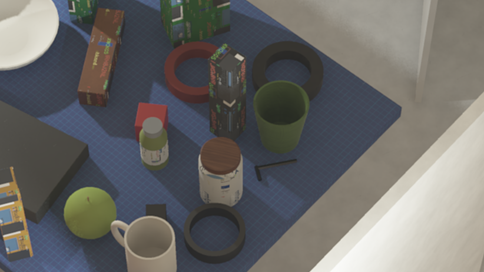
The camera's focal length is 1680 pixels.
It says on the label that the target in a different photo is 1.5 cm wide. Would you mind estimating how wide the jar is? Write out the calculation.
Depth ≈ 250.3 cm
Endpoints: (199, 171), (242, 171)
Span in the image = 242 − 199 = 43 px
True span = depth × span in the image ÷ focal length = 250.3 × 43 ÷ 1680 = 6.4 cm
